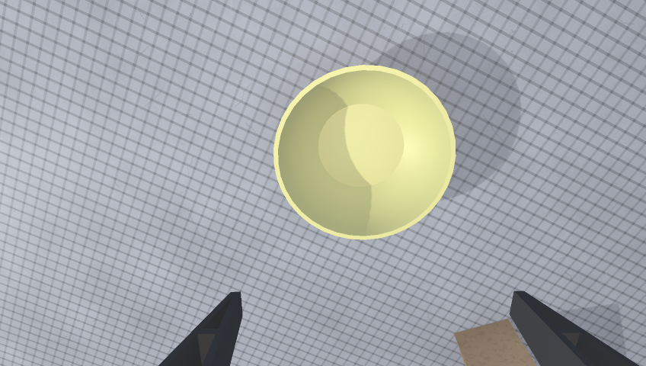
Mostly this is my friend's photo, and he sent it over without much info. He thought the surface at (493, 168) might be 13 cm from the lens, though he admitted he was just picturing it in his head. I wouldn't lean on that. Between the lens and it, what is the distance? 27.8 cm
